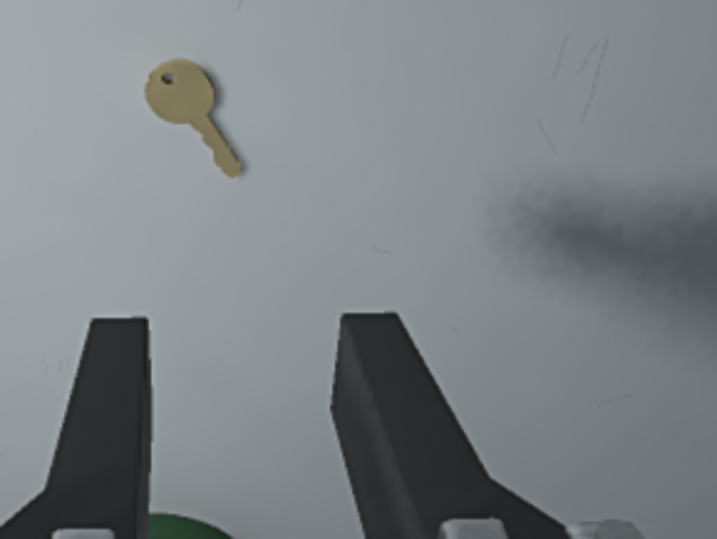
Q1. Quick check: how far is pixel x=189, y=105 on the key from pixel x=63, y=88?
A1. ~3.8 centimetres

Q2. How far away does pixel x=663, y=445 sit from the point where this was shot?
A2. ~33.3 centimetres

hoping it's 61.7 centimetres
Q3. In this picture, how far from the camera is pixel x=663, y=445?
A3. ~33.3 centimetres

